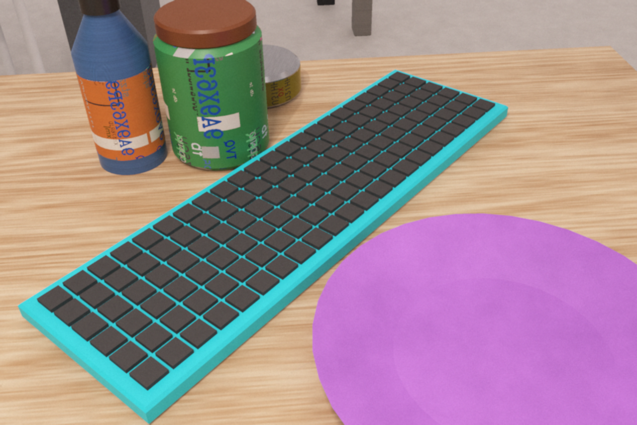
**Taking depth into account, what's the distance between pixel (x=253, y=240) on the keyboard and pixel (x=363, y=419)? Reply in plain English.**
Looks like 0.165 metres.

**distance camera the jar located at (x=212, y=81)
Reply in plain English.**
The camera is 0.506 metres from the jar located at (x=212, y=81).

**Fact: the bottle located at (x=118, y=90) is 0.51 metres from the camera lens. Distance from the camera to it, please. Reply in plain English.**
That's 0.51 metres.

